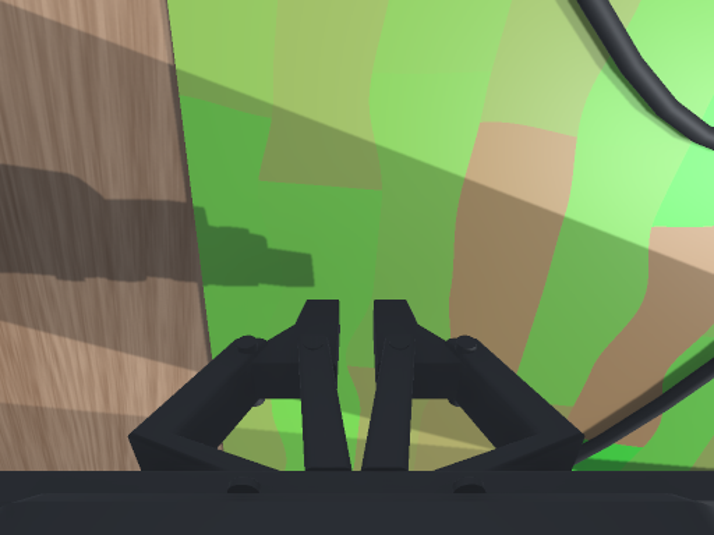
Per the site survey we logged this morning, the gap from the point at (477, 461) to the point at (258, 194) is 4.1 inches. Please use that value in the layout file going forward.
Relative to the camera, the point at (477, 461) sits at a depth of 3.6 inches.
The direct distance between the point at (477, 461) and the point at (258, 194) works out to 4.1 inches.
